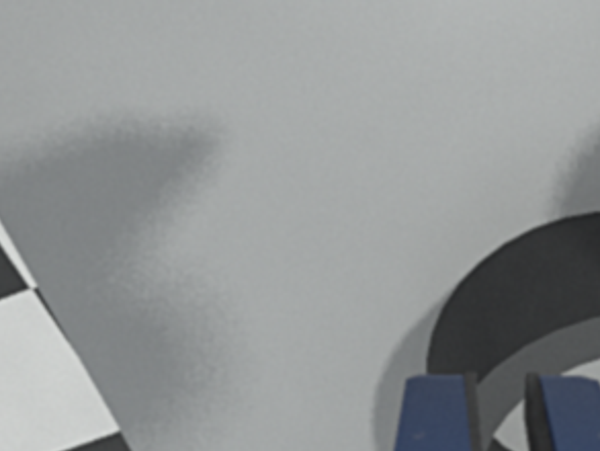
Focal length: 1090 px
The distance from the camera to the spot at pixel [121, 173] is 0.279 metres.
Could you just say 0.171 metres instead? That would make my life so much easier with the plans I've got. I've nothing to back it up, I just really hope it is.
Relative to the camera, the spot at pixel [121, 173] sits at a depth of 0.279 metres.
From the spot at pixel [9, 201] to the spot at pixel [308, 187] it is 0.075 metres.
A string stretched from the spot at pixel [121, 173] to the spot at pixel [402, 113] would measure 0.071 metres.
